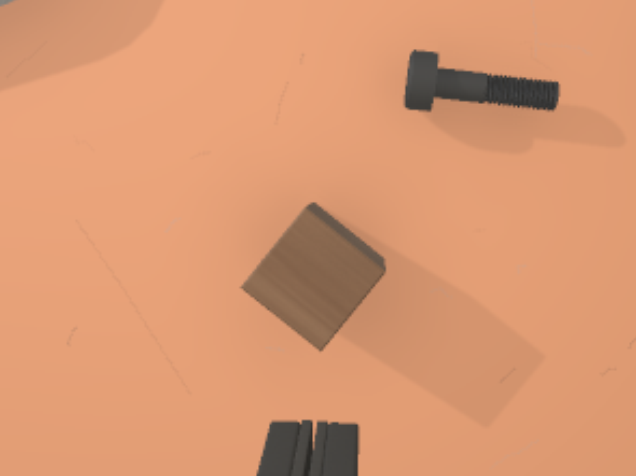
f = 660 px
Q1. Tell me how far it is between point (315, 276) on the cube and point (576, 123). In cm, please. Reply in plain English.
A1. Estimated: 10.2 cm.

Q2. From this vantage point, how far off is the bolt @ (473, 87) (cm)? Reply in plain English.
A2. The camera is 20.2 cm from the bolt @ (473, 87).

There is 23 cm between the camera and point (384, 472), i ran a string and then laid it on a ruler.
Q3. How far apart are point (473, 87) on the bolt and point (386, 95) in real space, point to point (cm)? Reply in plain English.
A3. I get 3 cm.

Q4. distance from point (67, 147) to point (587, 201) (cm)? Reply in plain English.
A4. 17.5 cm

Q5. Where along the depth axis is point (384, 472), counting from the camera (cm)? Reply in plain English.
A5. The camera is 23 cm from point (384, 472).

